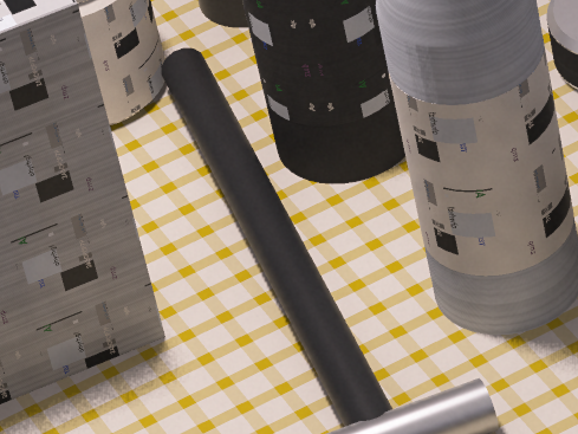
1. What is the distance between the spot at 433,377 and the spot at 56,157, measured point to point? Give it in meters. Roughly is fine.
0.2 m
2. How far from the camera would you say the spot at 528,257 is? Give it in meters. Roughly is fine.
2.1 m
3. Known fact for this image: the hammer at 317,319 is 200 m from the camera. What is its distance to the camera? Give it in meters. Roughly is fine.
I think there's been a mix-up: it looks like 2.1 m, not 200 m.
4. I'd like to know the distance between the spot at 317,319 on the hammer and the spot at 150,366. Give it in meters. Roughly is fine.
0.1 m
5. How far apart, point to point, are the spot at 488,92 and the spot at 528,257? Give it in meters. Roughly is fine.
0.1 m
